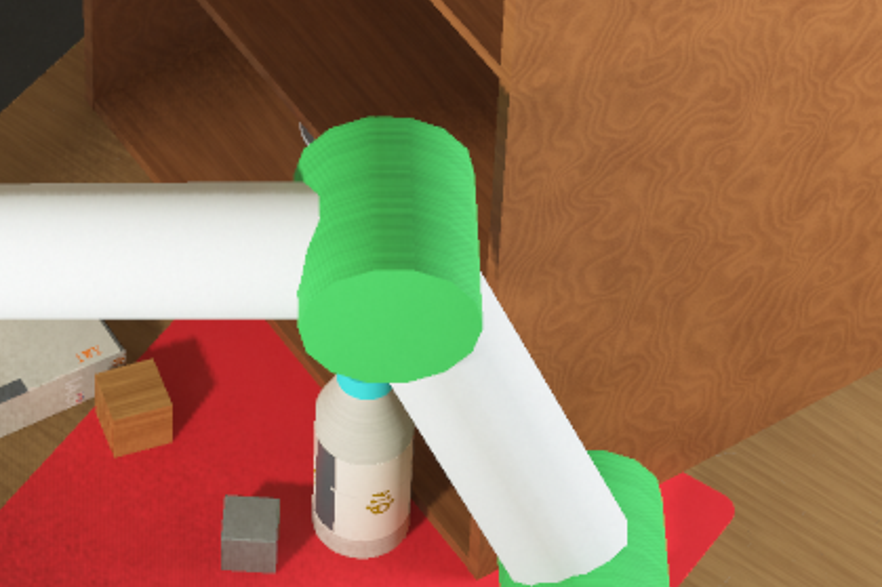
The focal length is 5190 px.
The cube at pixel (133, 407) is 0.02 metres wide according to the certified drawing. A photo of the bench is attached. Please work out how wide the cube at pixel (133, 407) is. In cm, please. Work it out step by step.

Physical size = 2.0 cm, as given
So the width is 2.0 cm.
